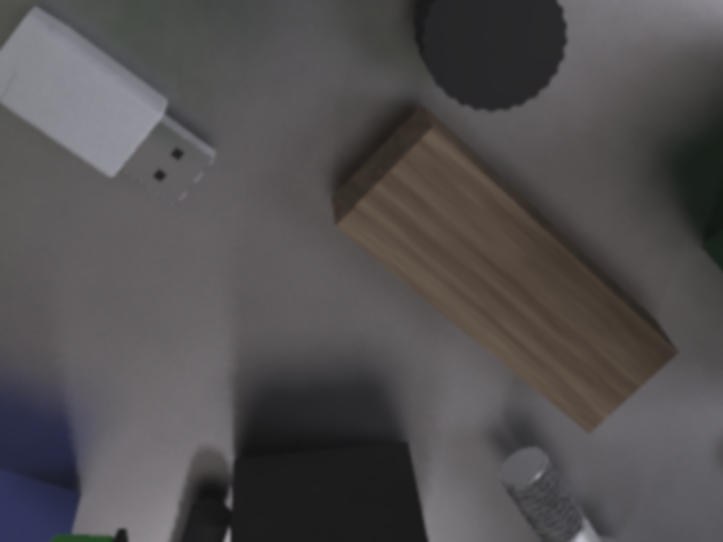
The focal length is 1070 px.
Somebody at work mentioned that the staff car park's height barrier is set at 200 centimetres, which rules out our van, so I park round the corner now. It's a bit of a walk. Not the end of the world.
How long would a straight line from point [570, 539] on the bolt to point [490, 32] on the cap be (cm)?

11 centimetres

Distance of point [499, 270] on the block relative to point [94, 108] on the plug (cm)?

8 centimetres

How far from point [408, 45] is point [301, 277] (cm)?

5 centimetres

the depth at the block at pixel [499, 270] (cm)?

20 centimetres

